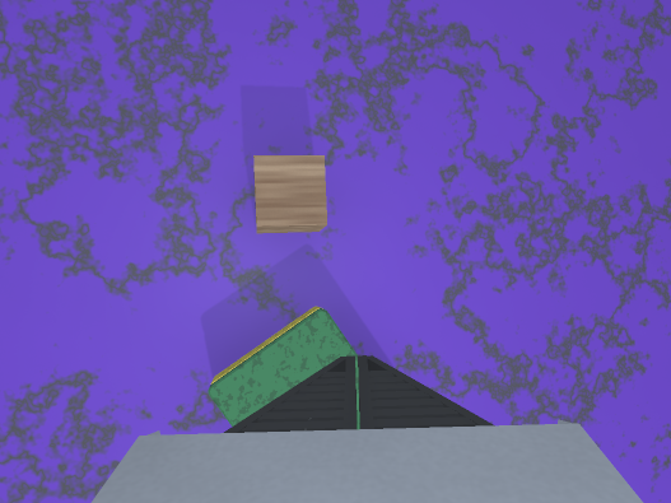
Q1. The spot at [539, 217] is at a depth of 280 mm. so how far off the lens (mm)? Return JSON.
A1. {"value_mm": 280}

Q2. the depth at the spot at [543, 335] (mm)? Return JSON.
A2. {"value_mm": 276}

